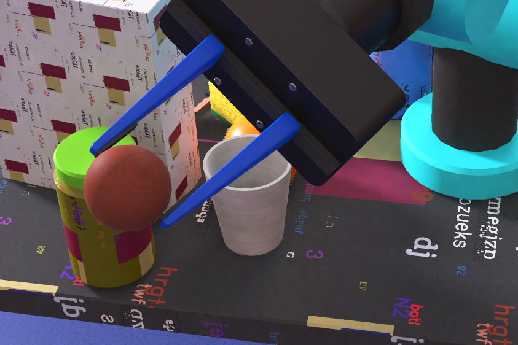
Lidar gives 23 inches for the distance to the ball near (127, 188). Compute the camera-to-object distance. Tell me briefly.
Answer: That's 23 inches.
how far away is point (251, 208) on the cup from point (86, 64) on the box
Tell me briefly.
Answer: 7.1 inches
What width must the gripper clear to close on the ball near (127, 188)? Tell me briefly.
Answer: 1.7 inches wide.
